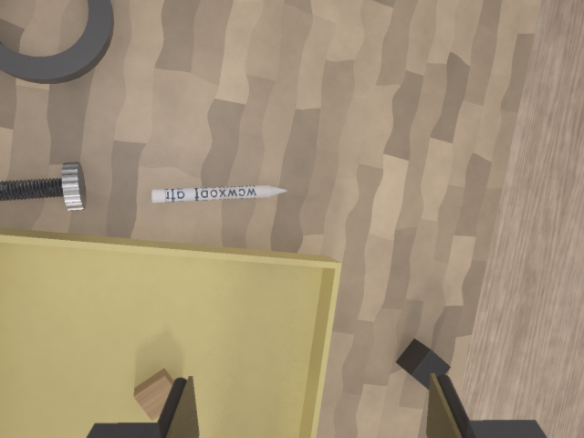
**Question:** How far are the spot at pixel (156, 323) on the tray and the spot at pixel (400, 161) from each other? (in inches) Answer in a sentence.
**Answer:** Measured in 3D, the distance from the spot at pixel (156, 323) on the tray to the spot at pixel (400, 161) is 11.2 in.

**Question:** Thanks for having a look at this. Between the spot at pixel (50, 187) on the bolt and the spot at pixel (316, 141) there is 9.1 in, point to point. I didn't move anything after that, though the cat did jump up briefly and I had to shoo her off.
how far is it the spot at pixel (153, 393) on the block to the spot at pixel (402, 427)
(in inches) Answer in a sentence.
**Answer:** A string stretched from the spot at pixel (153, 393) on the block to the spot at pixel (402, 427) would measure 10.9 in.

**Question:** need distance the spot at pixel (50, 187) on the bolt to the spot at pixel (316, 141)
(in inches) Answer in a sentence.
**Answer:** The 3D distance between the spot at pixel (50, 187) on the bolt and the spot at pixel (316, 141) comes to 9.1 in.

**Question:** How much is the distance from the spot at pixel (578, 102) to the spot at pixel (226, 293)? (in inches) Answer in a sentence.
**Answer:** In the real scene, the spot at pixel (578, 102) and the spot at pixel (226, 293) are separated by 55.3 in, point to point.

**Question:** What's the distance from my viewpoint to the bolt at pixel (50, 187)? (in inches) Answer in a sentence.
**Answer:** The bolt at pixel (50, 187) is at a depth of 14.1 in.

